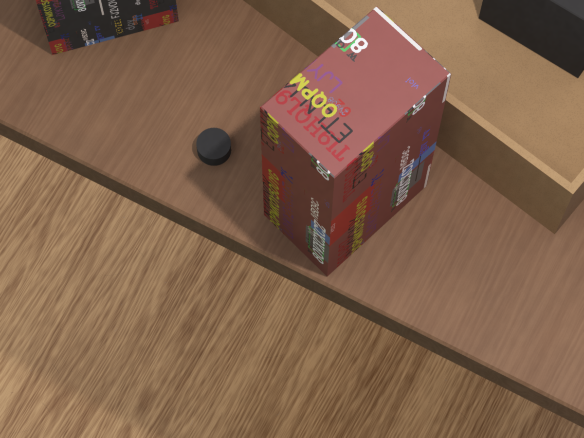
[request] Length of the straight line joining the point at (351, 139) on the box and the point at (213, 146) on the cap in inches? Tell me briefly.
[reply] 7.9 inches
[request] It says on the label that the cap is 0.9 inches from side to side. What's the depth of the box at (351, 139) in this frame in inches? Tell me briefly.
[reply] It's 34.9 inches away.
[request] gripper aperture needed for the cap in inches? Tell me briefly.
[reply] The answer is 0.9 inches.
